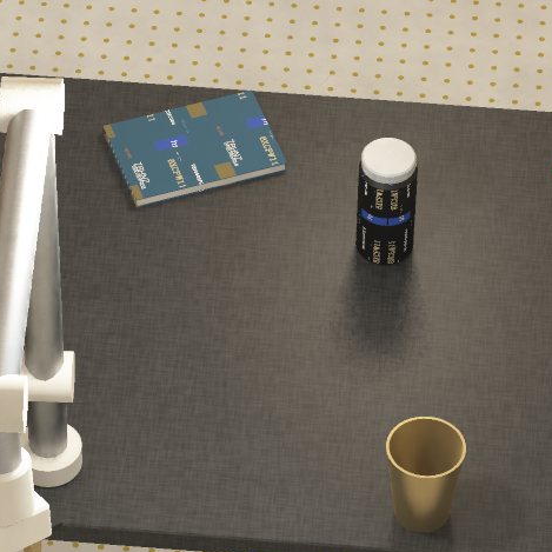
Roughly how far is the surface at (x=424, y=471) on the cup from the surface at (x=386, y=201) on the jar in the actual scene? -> 0.33 m.
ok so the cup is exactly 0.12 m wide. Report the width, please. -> 0.12 m.
